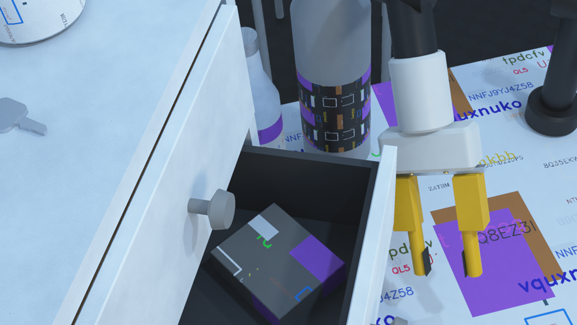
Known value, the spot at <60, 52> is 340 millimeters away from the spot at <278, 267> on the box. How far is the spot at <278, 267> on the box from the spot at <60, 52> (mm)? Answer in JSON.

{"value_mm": 340}

